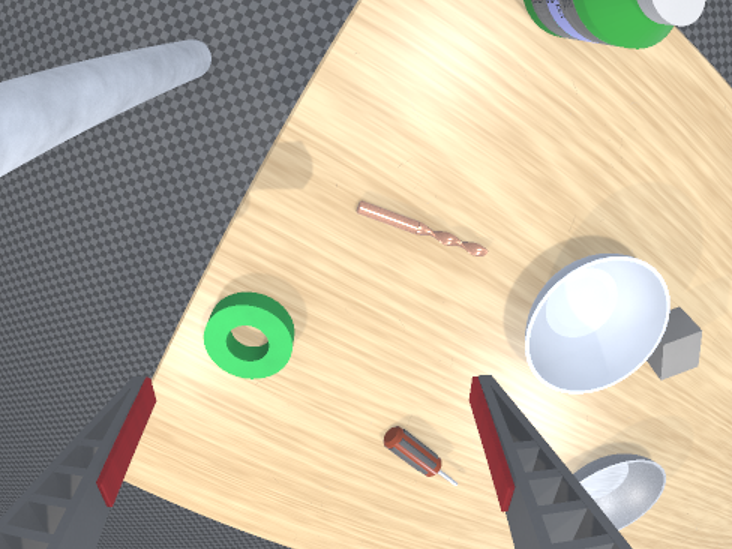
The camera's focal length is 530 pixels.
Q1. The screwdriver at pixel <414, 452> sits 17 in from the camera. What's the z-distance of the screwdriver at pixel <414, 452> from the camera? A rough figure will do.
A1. 17 in

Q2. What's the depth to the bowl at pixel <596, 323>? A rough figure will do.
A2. 16 in

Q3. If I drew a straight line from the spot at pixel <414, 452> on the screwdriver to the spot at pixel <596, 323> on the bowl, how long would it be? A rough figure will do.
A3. 7 in

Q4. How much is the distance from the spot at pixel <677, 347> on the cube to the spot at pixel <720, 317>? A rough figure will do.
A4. 3 in

